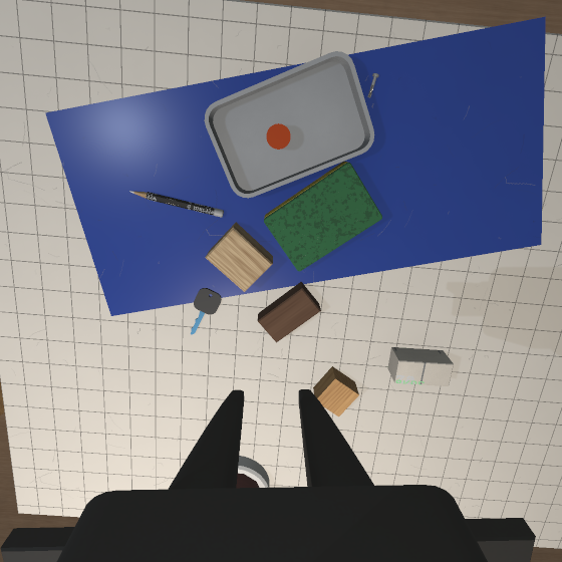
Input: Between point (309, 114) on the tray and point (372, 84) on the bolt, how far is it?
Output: 0.065 metres
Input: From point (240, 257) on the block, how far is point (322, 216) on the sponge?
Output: 0.091 metres
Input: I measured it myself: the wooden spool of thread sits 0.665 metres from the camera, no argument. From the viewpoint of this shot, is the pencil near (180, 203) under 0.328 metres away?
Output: no
